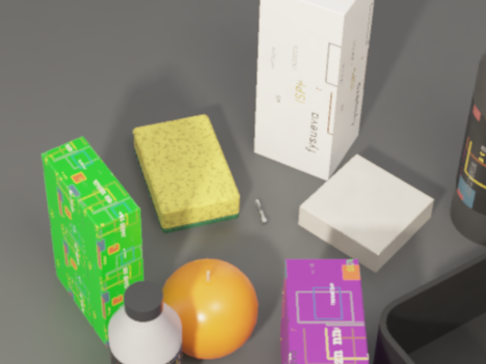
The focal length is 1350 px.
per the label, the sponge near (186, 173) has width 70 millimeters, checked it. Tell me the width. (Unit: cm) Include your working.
Physical size ≈ 7.0 cm (given)
No estimate is needed, so the answer is 7.0 cm.
